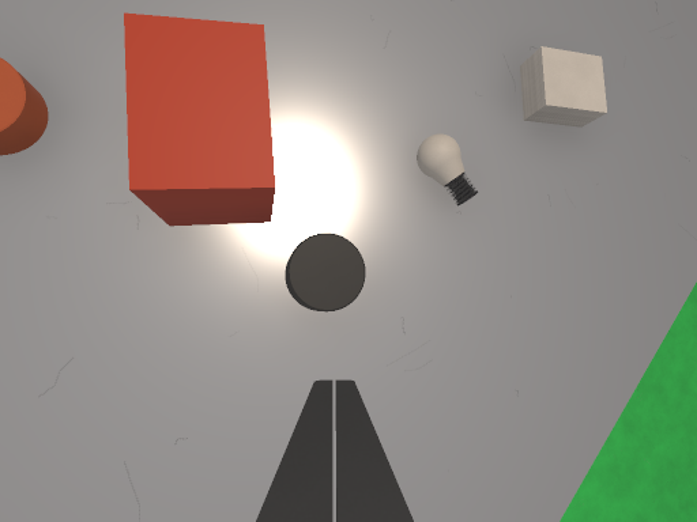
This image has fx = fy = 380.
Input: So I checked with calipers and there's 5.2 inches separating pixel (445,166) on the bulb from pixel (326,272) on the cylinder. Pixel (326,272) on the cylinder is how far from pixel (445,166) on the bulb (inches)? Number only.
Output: 5.2
